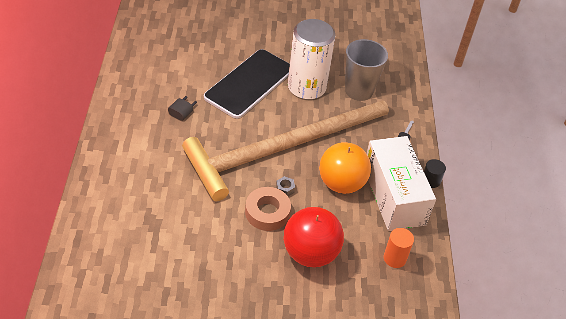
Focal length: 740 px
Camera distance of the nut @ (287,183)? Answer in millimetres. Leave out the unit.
1110

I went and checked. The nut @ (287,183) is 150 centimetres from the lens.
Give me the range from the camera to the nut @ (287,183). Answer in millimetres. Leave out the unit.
1500

